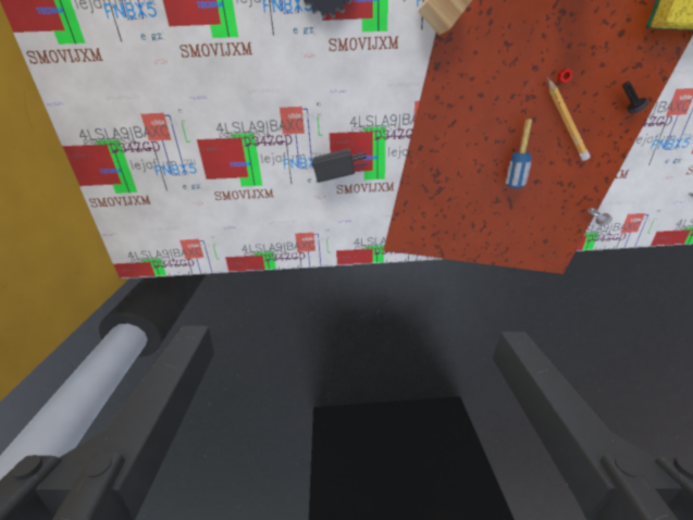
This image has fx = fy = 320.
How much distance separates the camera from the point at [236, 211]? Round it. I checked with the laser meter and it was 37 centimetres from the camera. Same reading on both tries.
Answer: 37 centimetres
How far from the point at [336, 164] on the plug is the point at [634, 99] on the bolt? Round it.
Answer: 31 centimetres
